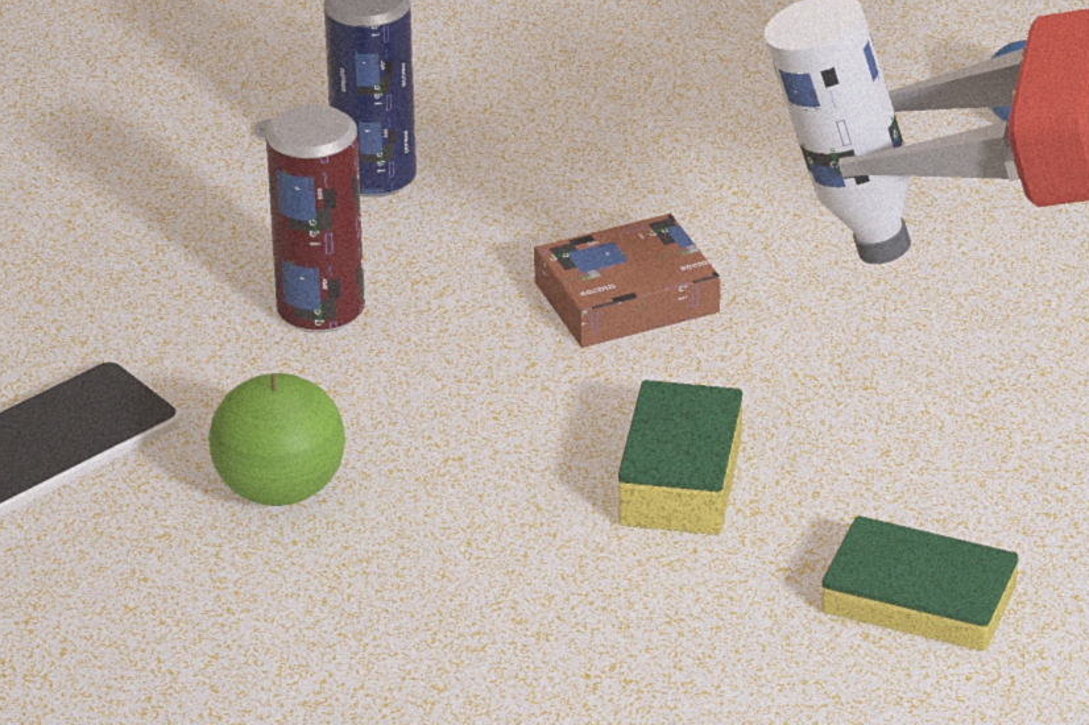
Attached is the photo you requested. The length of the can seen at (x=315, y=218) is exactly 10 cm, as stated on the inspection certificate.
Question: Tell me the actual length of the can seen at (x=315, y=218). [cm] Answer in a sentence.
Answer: It's 10 cm long.

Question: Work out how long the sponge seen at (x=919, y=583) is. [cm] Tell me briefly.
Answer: 7 cm end to end.

